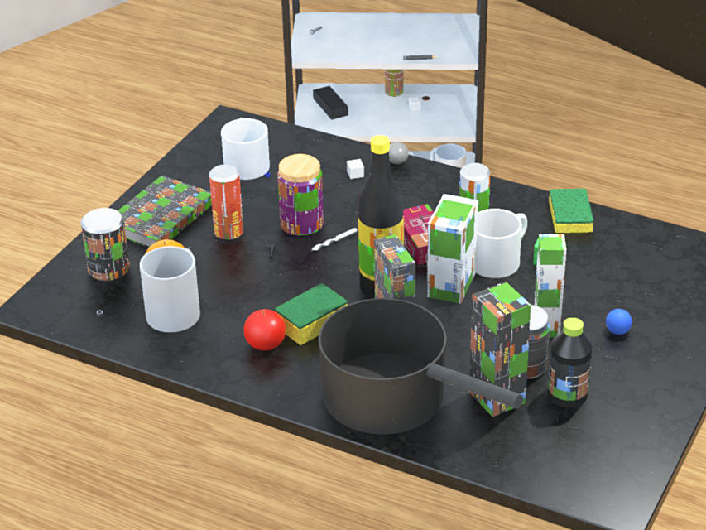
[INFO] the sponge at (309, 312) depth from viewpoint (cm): 271
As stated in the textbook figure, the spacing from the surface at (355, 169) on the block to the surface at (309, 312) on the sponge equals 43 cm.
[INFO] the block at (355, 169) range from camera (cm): 286
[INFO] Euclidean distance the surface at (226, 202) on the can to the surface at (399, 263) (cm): 40
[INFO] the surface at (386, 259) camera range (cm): 242
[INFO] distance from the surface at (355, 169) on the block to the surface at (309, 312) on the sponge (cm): 43
